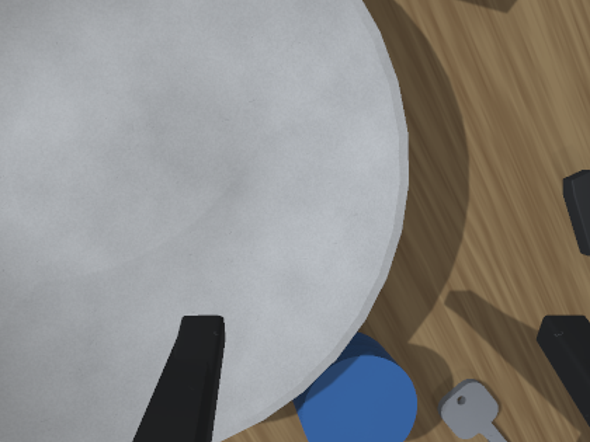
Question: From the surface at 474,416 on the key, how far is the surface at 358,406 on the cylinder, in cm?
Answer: 6.4

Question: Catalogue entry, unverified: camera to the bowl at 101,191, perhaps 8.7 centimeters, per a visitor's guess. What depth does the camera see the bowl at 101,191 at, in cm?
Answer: 17.5

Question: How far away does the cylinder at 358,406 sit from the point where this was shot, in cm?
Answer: 18.5

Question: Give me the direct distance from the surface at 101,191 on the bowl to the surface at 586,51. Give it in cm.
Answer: 19

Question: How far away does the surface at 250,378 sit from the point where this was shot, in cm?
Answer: 17.3

